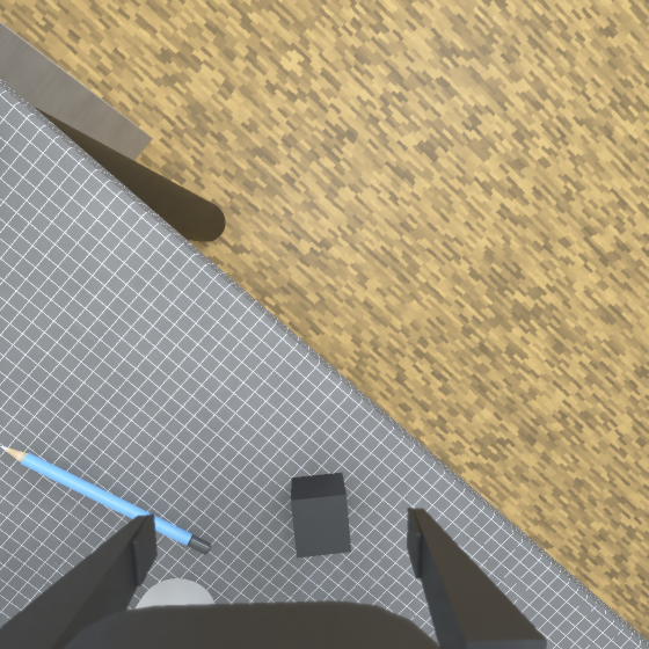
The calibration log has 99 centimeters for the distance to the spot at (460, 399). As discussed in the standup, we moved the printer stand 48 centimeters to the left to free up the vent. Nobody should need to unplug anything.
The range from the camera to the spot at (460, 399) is 99 centimeters.
